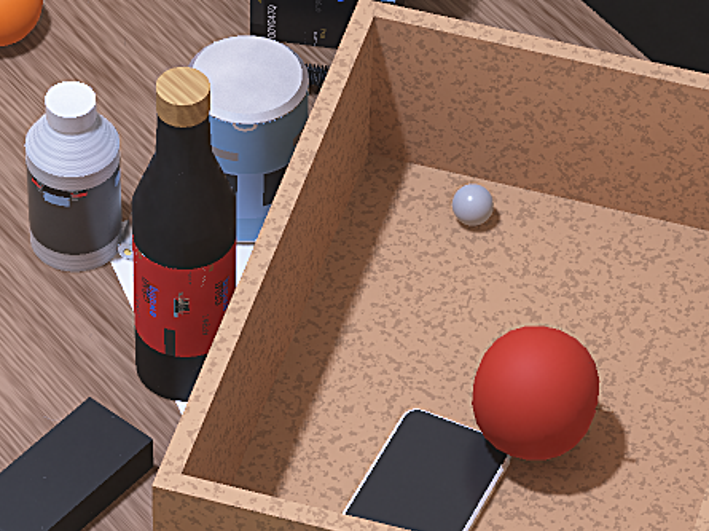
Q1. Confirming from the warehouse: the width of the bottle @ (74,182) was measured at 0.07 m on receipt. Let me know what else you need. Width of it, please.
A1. 0.07 m

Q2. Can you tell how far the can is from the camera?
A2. About 2.9 m

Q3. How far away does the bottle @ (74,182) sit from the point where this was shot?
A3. About 2.91 m

